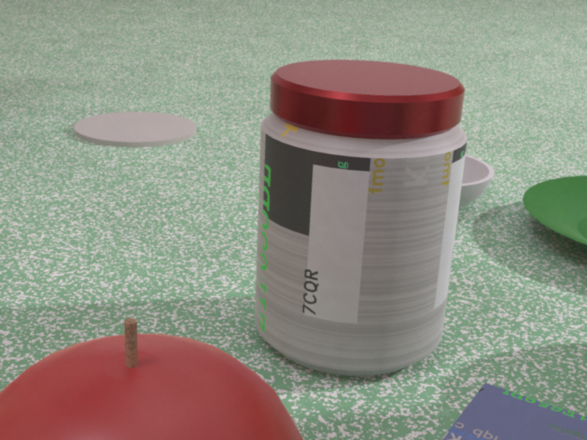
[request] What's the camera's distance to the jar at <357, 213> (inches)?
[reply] 10.7 inches
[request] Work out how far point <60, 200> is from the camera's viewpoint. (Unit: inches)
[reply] 18.3 inches
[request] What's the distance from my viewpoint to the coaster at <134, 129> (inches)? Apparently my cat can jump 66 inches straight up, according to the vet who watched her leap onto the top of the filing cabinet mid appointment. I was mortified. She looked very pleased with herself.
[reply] 23.7 inches
